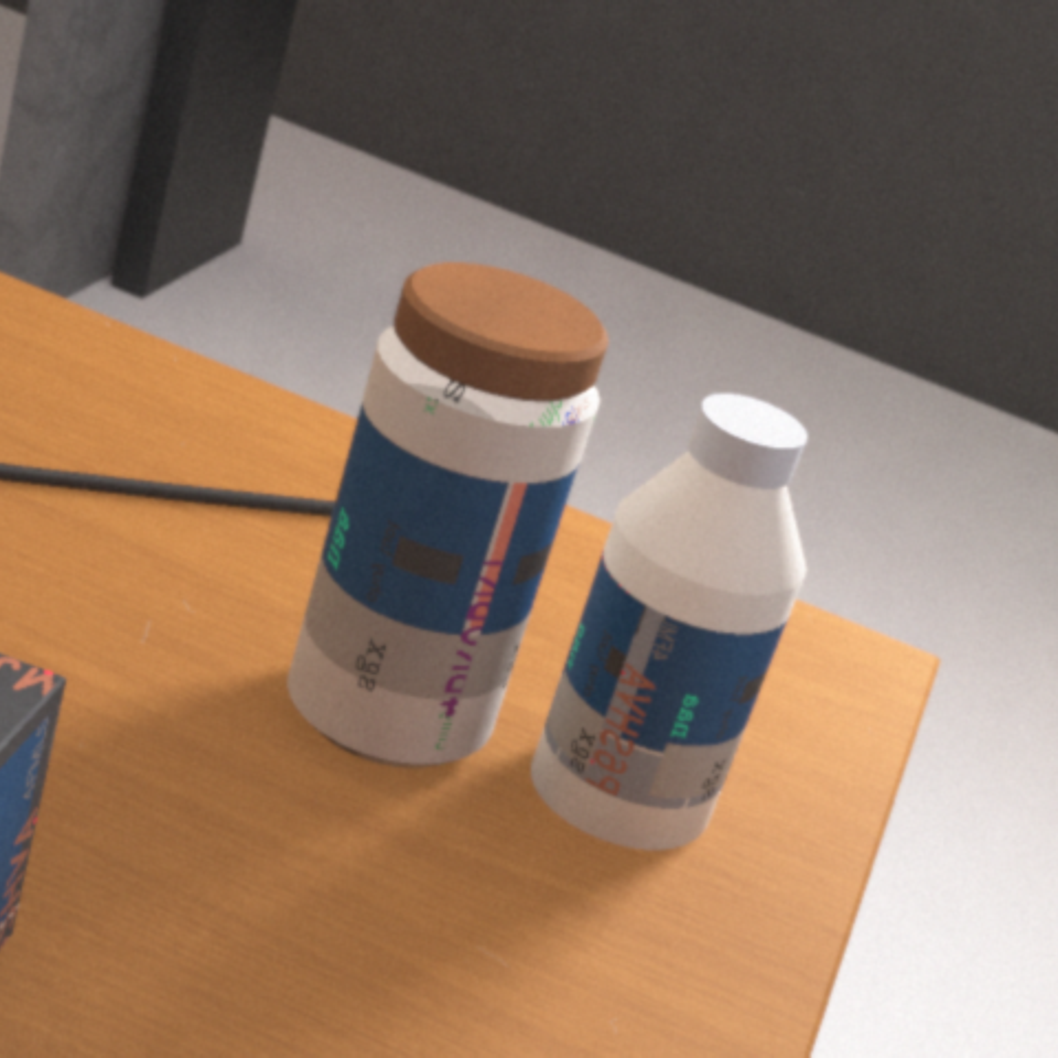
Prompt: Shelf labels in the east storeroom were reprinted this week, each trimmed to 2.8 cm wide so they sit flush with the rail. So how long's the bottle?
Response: 13.3 cm

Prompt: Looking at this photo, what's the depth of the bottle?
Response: 57.8 cm

